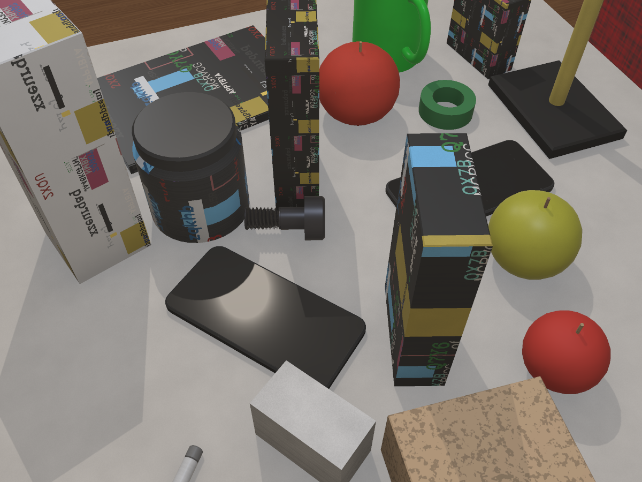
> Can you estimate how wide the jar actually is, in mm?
84
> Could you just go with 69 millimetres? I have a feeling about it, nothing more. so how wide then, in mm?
84
